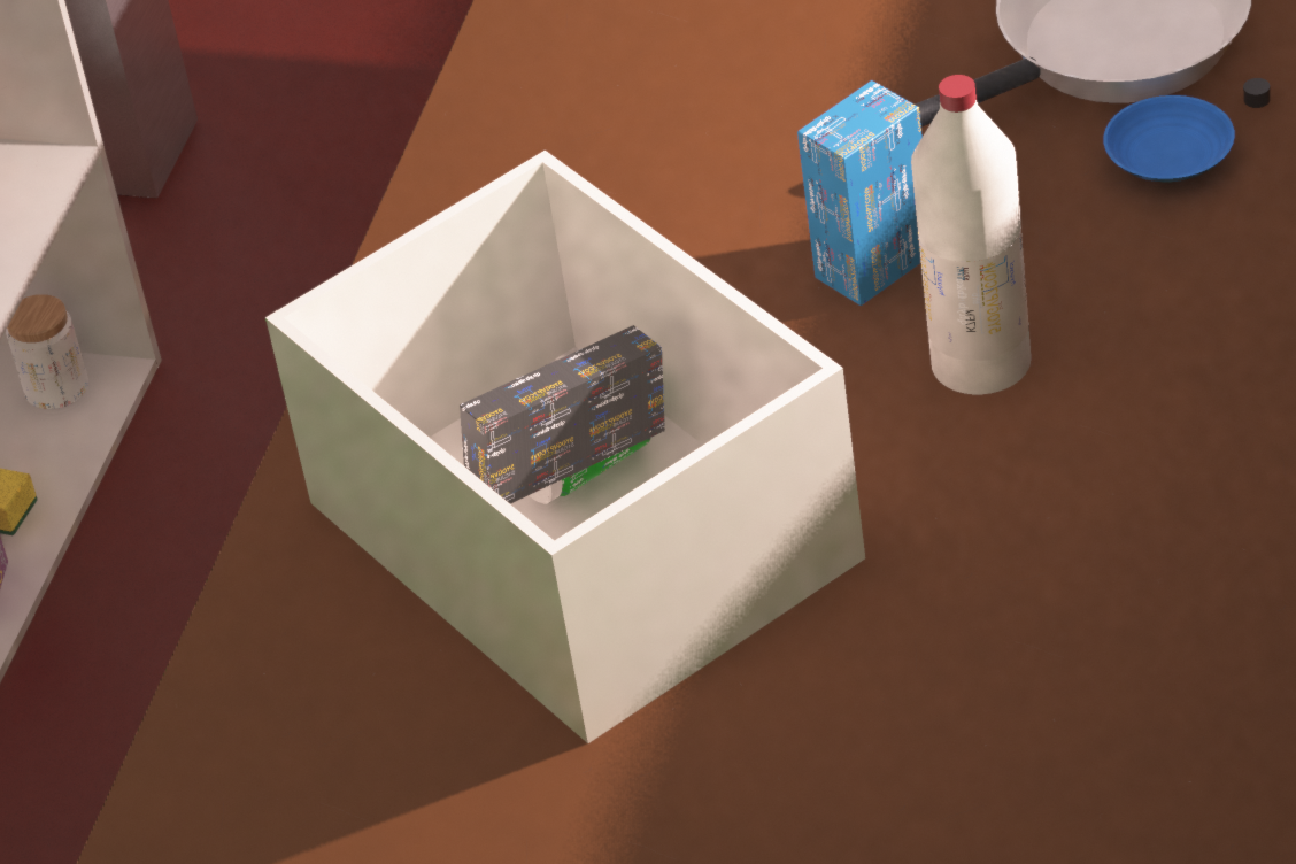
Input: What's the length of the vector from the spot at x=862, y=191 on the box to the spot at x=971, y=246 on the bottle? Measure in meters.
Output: About 0.17 meters
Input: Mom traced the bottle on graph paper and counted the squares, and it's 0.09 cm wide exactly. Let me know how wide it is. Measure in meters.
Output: That 0.09 cm doesn't fit this picture. I'd estimate 0.09 meters.
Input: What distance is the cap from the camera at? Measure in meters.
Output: About 3.92 meters
